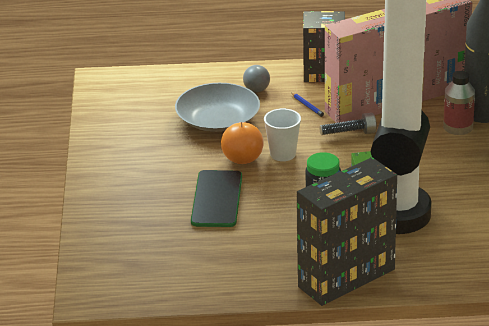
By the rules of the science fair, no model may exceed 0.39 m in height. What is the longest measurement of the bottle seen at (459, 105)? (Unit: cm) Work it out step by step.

Distance ≈ 313.3 cm
Opposite edges: (457, 134), (461, 71)
Apparent size = √((461 - 457)² + (134 - 71)²) = 63 px
Focal length ≈ 1720 px
True size = distance × apparent size / focal length = 313.3 × 63 / 1720 = 11.5 cm
